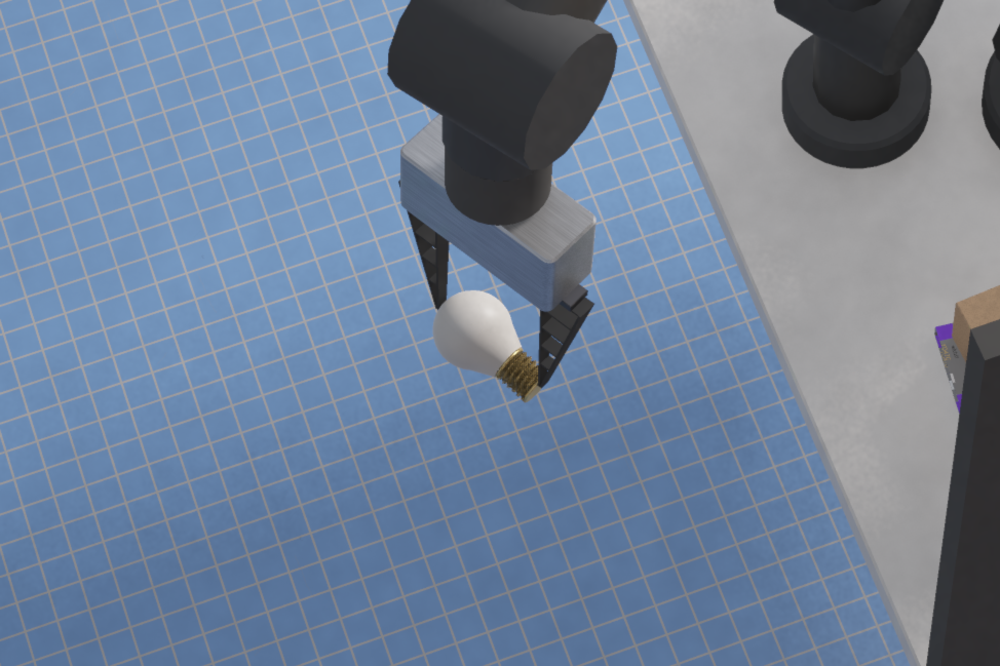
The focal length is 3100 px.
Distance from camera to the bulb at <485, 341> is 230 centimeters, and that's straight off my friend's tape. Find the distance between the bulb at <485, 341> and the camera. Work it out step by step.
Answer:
Depth = 230.0 cm (your figure)
Answer: 230.0 cm
